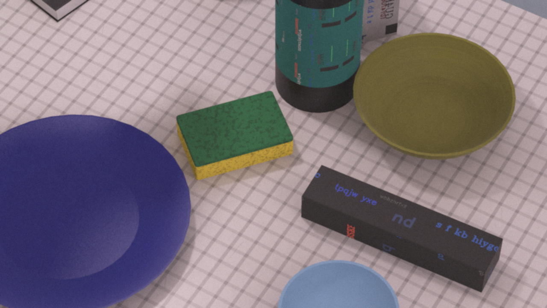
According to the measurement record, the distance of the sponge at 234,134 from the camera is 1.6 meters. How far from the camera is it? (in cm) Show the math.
Distance from the camera = 160.0 cm (your figure)
So the depth is 160.0 cm.
